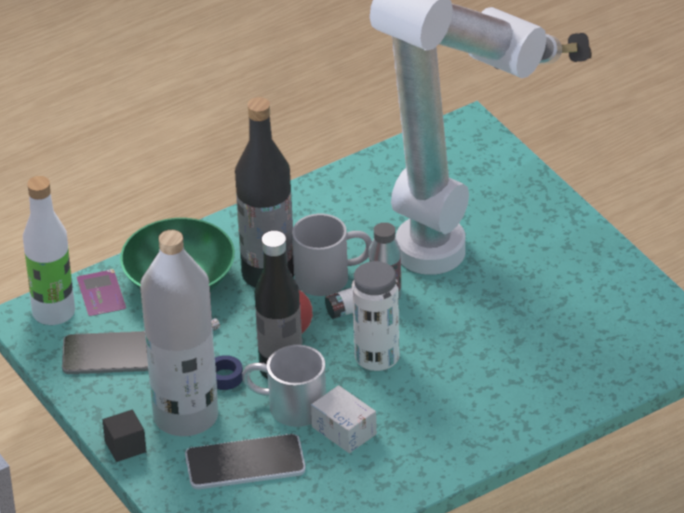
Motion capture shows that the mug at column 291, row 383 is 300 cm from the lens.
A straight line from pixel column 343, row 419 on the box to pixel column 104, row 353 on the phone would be 27 cm long.
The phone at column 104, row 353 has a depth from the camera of 311 cm.
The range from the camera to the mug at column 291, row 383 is 300 cm.
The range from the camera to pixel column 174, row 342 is 295 cm.
